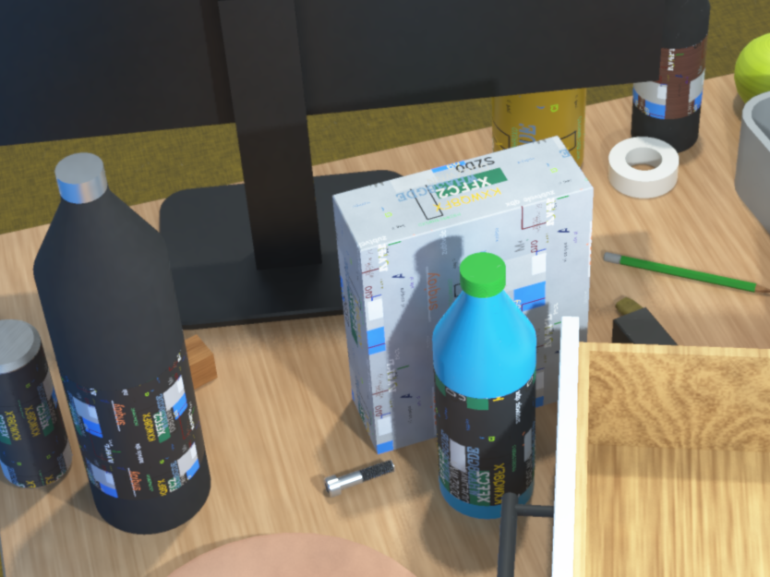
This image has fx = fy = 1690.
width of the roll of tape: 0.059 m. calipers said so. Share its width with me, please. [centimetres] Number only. 5.9
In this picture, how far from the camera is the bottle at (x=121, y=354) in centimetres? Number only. 110.3
